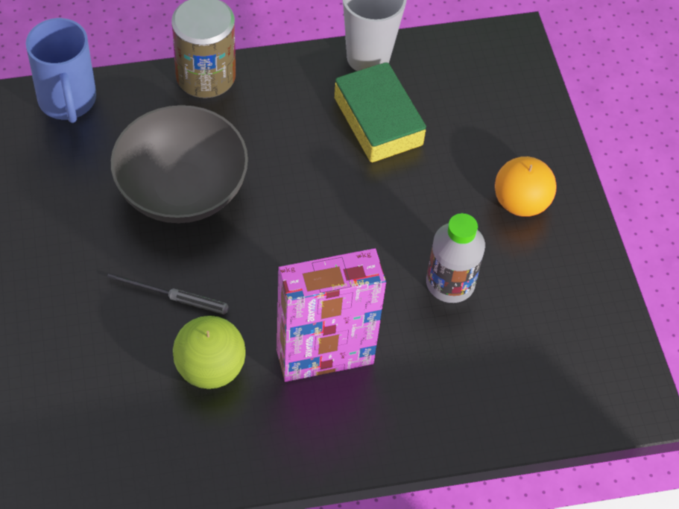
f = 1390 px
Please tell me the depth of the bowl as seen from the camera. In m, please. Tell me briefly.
Close to 1.65 m.
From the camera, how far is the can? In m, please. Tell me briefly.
Close to 1.62 m.
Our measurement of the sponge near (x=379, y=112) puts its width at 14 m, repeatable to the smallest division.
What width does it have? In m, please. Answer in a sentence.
It looks closer to 0.08 m, so I'd double-check that 14 m.
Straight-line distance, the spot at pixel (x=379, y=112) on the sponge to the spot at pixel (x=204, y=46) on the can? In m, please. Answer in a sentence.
It comes to 0.22 m.
